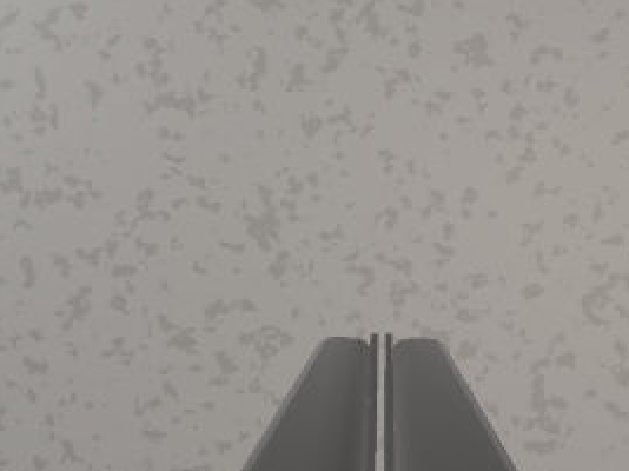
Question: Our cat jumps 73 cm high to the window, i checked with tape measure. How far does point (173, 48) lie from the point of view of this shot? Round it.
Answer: Approx. 13 cm.

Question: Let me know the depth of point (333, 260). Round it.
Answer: Approx. 14 cm.

